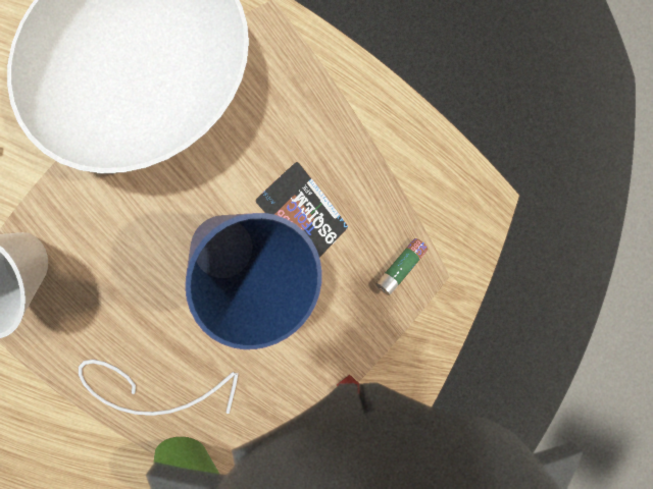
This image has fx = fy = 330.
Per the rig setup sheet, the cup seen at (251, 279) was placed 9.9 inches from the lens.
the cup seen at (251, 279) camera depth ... 9.9 inches
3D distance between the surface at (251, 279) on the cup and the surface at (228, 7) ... 8 inches
